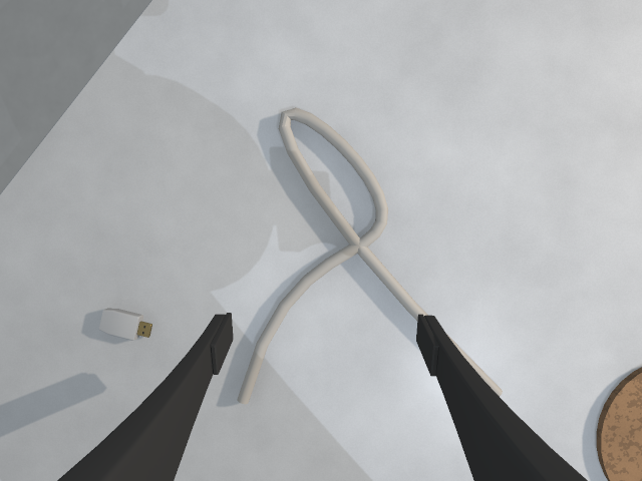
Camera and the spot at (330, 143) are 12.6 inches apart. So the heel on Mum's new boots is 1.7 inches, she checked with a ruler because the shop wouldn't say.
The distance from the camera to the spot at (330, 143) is 12.6 inches.
